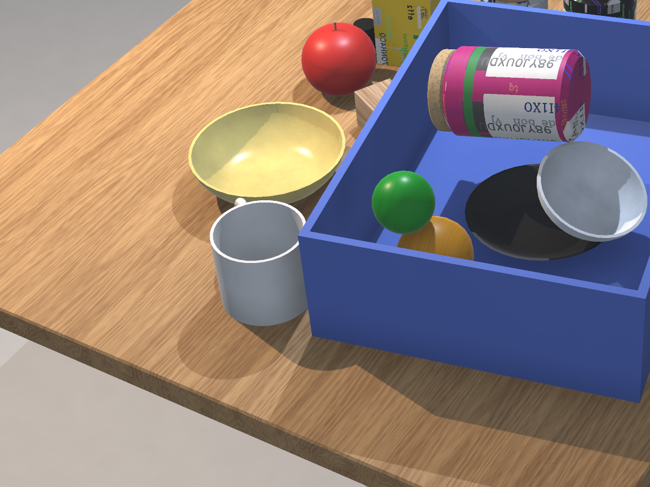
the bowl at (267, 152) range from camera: 1.57 m
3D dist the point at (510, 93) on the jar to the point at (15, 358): 1.24 m
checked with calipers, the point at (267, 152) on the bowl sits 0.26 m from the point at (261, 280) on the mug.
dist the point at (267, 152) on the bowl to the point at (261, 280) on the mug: 0.26 m
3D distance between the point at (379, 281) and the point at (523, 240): 0.2 m
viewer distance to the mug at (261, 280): 1.3 m
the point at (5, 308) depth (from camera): 1.39 m
